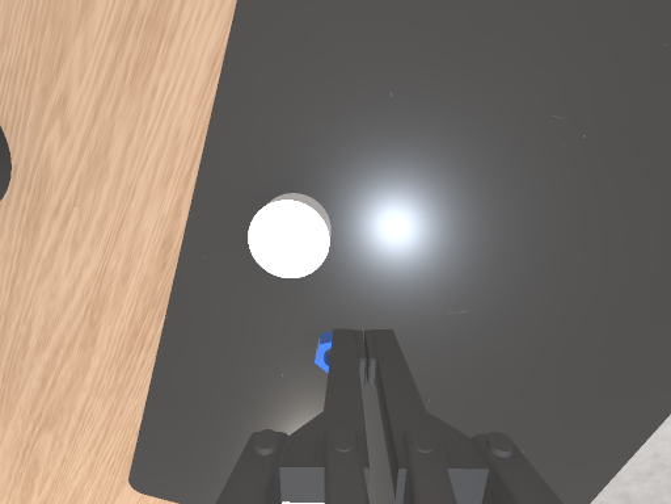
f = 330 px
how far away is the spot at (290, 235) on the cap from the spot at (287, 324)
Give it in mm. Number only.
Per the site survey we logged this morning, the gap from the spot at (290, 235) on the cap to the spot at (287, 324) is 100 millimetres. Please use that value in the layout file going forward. 100
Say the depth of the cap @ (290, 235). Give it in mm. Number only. 237
